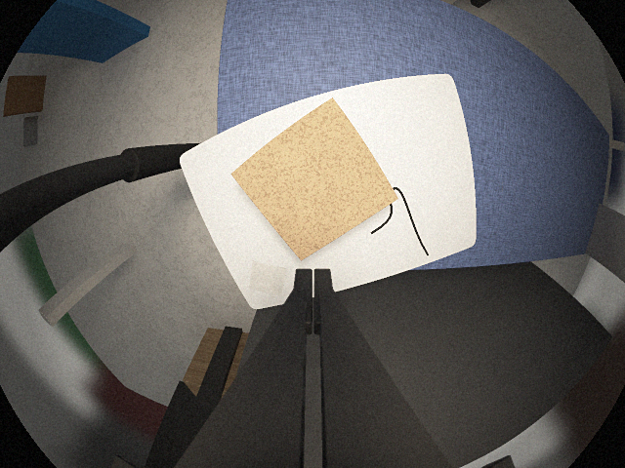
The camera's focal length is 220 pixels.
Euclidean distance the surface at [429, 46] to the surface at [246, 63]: 0.397 metres.
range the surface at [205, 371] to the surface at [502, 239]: 1.755 metres.
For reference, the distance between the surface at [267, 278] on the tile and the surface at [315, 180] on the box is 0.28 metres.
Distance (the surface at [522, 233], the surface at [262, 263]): 0.8 metres.
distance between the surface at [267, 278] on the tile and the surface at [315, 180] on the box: 0.28 metres.
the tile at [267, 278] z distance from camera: 0.515 metres.
